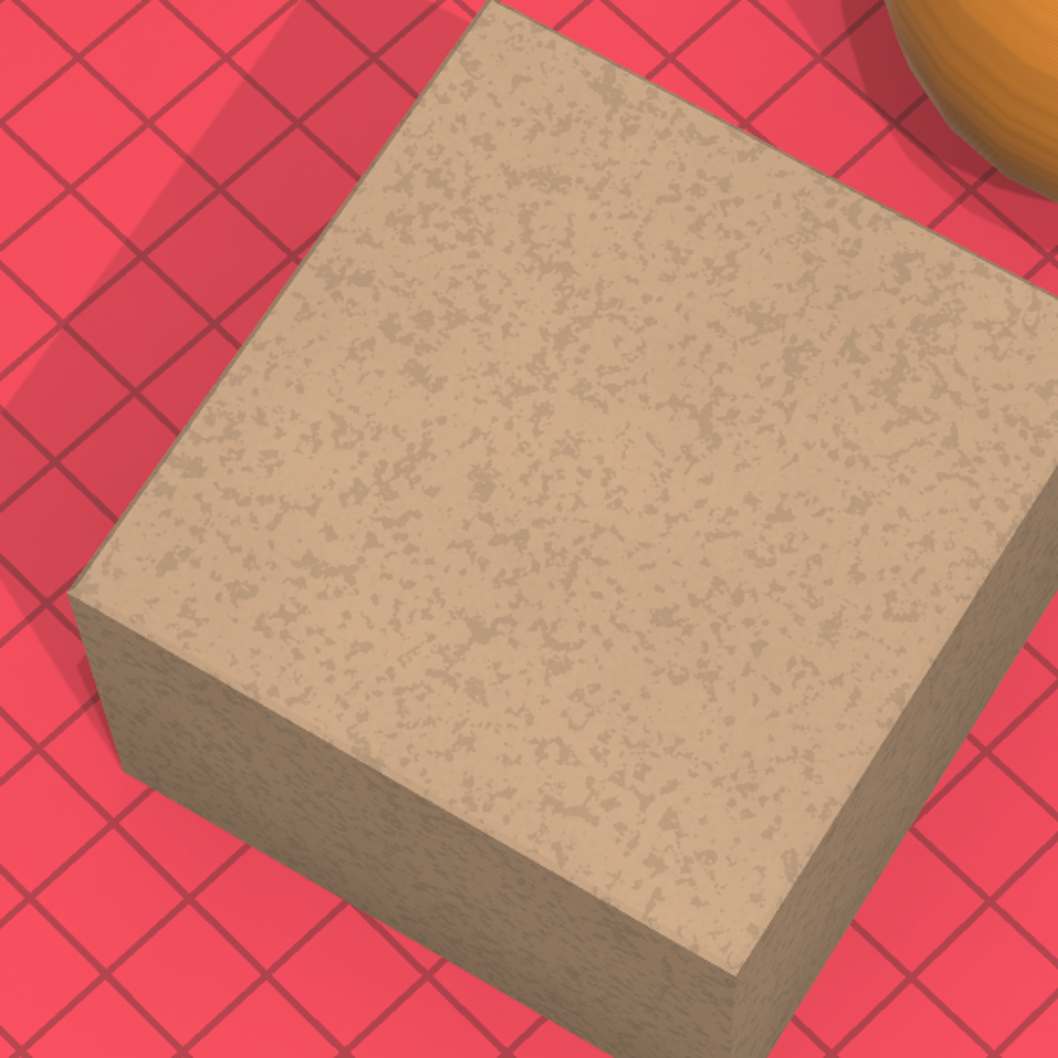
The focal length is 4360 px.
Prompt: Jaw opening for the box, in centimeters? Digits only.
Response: 10

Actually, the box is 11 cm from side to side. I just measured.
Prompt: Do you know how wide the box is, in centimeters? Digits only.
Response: 11

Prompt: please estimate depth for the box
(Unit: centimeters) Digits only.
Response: 53

